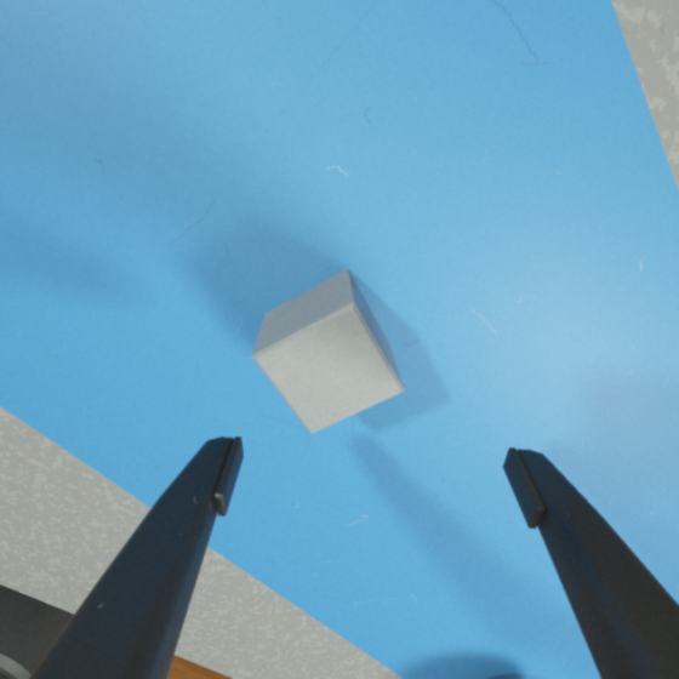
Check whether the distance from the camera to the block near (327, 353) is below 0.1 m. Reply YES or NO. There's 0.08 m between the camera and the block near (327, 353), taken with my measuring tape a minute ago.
YES
